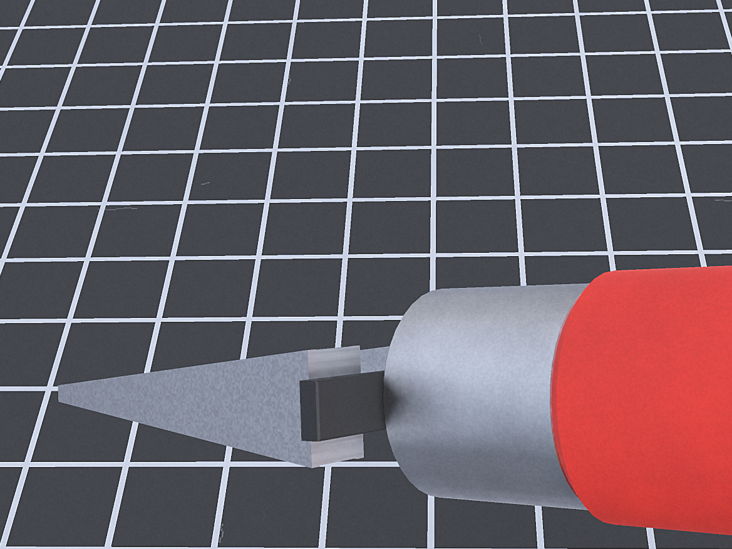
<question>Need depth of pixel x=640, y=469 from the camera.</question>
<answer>Around 28.3 cm.</answer>
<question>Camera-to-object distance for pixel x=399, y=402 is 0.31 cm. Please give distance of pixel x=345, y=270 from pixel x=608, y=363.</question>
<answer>Around 48.2 cm.</answer>
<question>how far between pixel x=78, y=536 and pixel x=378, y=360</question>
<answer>Around 29.5 cm.</answer>
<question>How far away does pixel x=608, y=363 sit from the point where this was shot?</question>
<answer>Around 28.6 cm.</answer>
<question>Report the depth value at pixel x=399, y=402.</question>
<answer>It looks closer to 32.3 cm, so I'd double-check that 0.31 cm.</answer>
